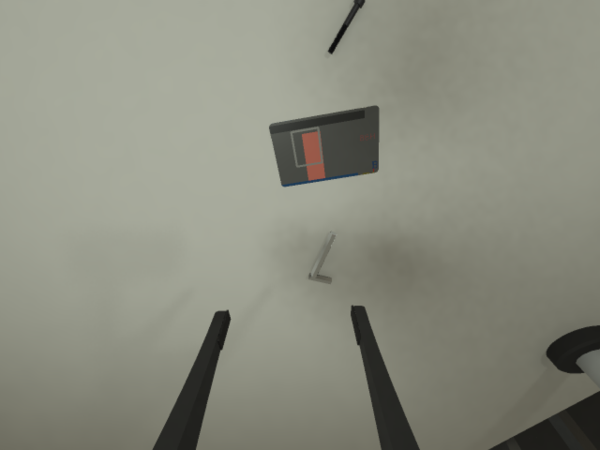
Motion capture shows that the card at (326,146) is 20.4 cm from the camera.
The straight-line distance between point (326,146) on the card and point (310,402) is 45.3 cm.
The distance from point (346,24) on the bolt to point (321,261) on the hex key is 19.5 cm.
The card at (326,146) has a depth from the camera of 20.4 cm.
